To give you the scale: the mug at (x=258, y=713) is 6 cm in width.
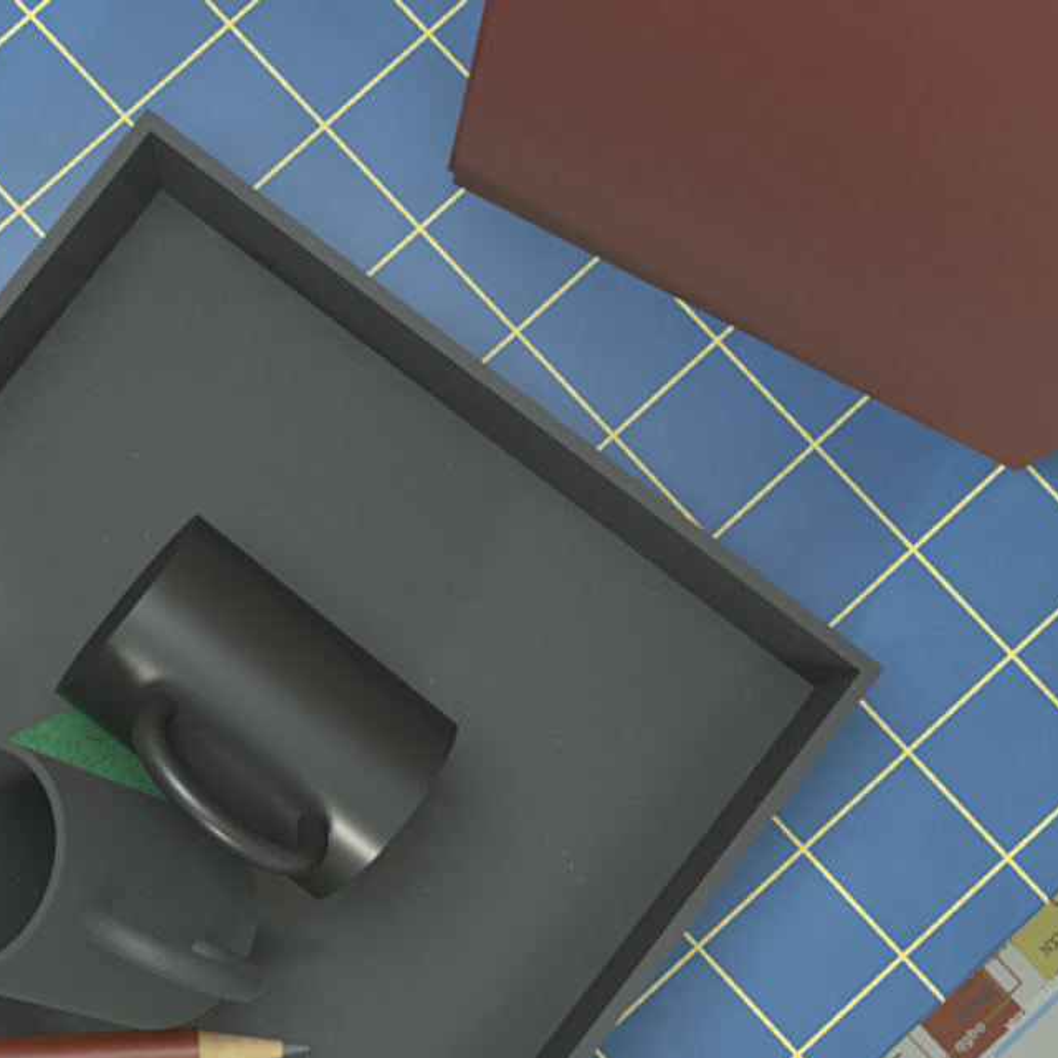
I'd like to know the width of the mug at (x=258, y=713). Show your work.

Actual size ≈ 6.0 cm, as given
No estimate is needed, so the answer is 6.0 cm.
